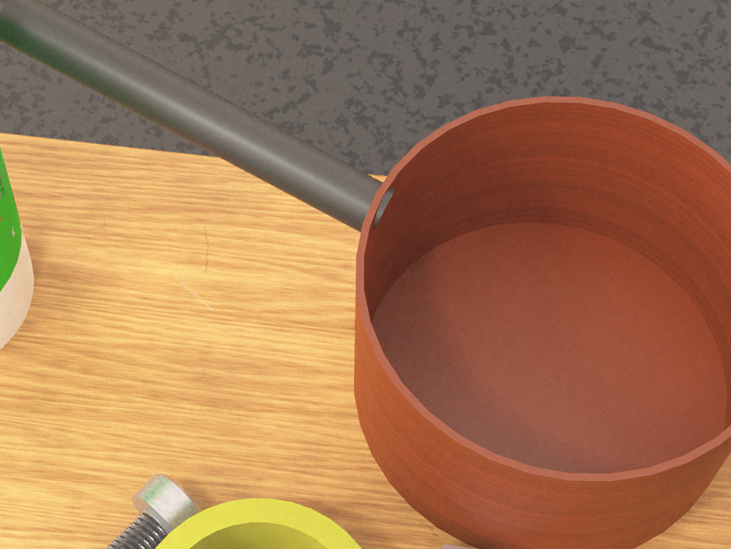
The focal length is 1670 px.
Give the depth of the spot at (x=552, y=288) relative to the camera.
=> 74.7cm.
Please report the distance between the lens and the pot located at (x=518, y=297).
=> 74.4cm.
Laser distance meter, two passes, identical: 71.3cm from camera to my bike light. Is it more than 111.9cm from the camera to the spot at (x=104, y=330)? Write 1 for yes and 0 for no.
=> 0
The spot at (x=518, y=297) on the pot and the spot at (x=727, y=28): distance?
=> 107.6cm.
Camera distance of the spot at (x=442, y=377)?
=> 72.3cm.
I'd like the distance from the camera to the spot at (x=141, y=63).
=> 66.3cm.
